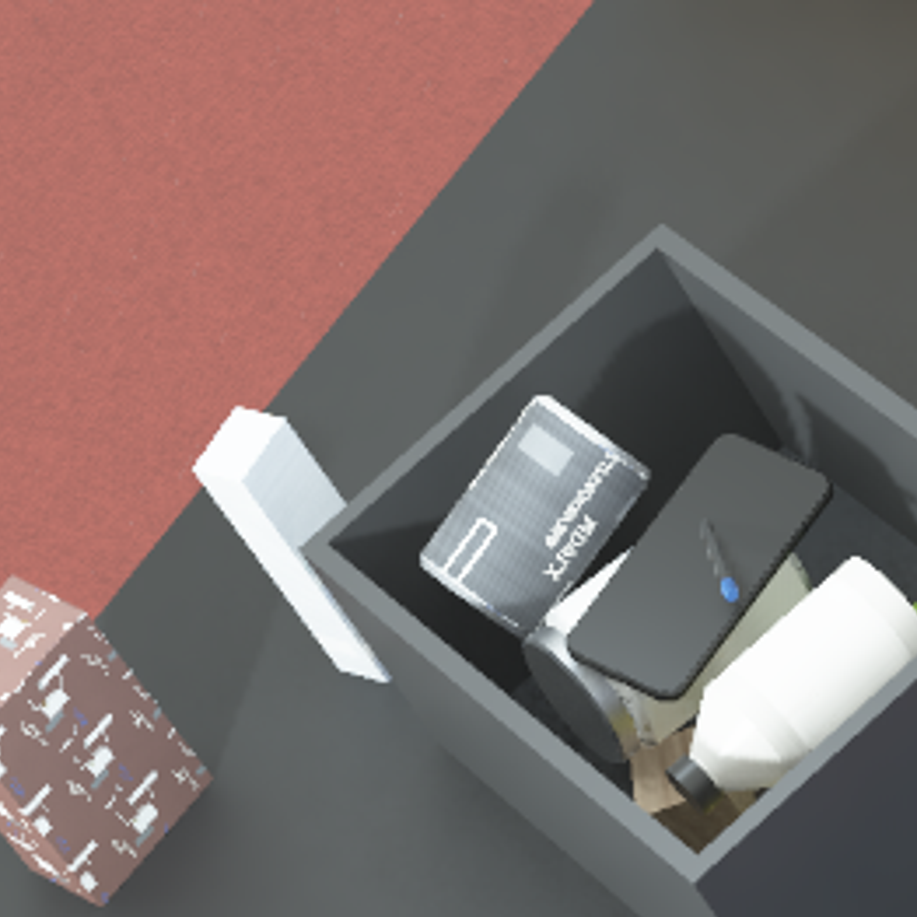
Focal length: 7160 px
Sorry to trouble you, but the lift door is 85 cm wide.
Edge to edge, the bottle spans 6 cm.
